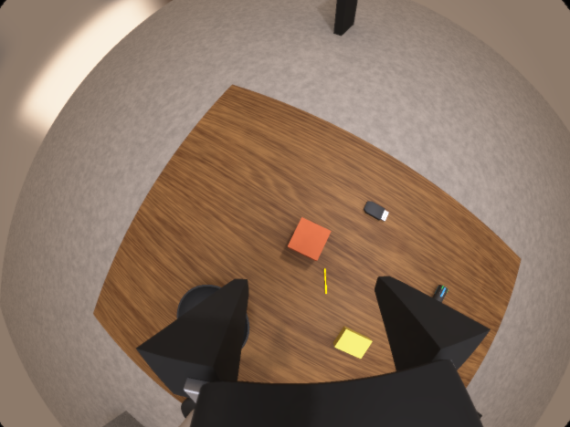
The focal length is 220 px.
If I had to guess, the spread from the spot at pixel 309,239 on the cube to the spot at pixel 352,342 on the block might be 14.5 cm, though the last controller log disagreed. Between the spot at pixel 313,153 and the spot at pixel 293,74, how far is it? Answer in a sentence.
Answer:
The distance from the spot at pixel 293,74 to the spot at pixel 313,153 is 157.1 cm.
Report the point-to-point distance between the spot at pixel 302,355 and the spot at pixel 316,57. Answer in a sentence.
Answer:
Going straight from the spot at pixel 302,355 to the spot at pixel 316,57 covers 209.6 cm.
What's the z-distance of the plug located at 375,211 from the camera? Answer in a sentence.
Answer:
The camera sees the plug located at 375,211 at a depth of 34.1 cm.
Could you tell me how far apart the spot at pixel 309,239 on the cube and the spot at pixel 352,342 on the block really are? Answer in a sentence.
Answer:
The spot at pixel 309,239 on the cube and the spot at pixel 352,342 on the block are 18 cm apart.
